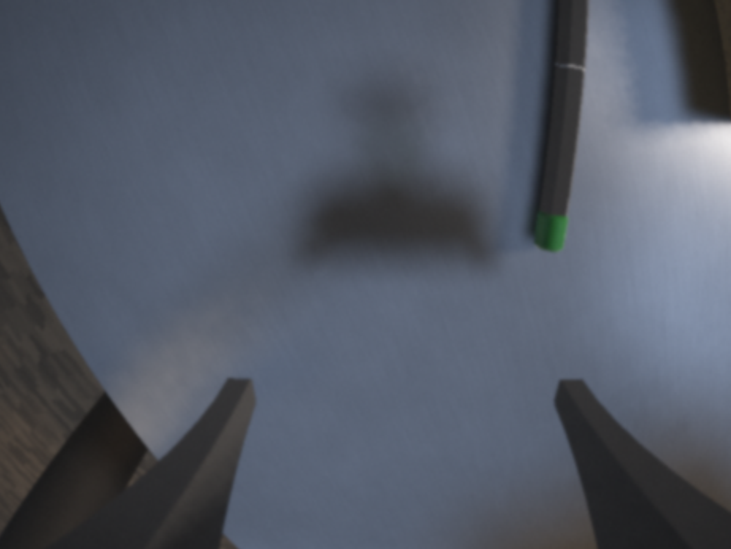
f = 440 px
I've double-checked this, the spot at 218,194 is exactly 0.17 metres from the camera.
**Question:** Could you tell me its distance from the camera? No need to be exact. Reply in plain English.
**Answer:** Along the camera's viewing axis, the spot at 218,194 is 0.17 metres out.

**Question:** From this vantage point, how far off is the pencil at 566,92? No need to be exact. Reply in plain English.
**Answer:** The z-distance from the camera to the pencil at 566,92 is 0.14 metres.

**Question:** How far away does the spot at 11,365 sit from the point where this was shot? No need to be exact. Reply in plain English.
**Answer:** Along the camera's viewing axis, the spot at 11,365 is 1.34 metres out.

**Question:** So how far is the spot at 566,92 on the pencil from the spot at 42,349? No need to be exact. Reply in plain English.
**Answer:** Measured in 3D, the distance from the spot at 566,92 on the pencil to the spot at 42,349 is 1.74 metres.

